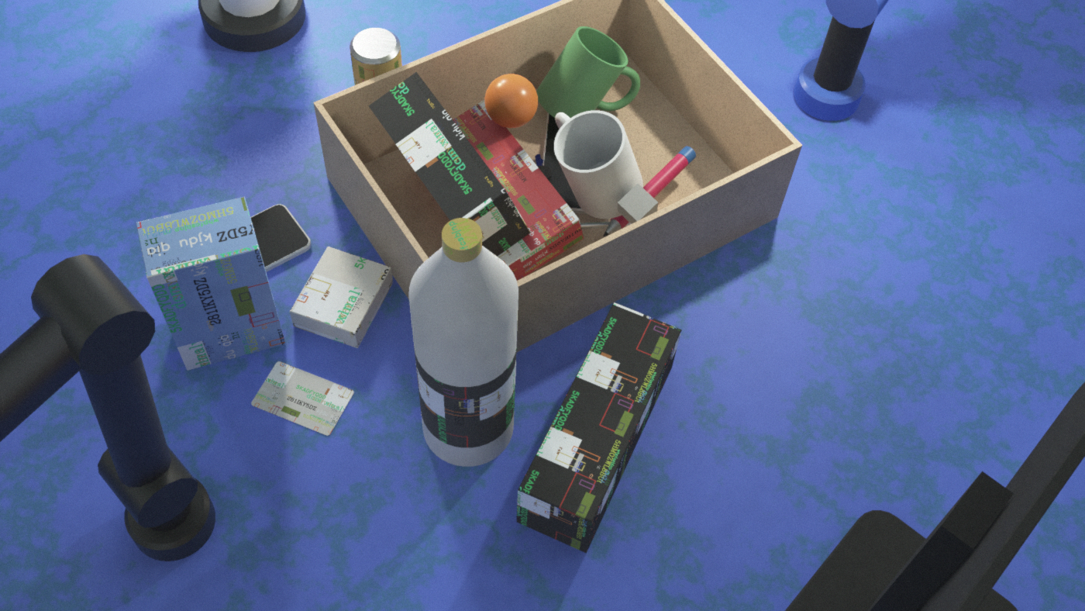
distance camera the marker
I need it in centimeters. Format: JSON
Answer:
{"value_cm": 124.6}
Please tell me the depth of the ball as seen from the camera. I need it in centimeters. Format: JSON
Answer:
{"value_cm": 121.5}
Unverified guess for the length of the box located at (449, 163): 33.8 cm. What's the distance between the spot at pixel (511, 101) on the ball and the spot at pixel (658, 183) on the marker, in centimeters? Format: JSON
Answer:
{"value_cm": 17.9}
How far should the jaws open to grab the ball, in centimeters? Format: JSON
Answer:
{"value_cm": 5.4}
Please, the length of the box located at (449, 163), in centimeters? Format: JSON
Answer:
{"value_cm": 19.9}
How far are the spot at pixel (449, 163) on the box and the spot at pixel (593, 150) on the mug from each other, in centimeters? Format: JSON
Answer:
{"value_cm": 17.9}
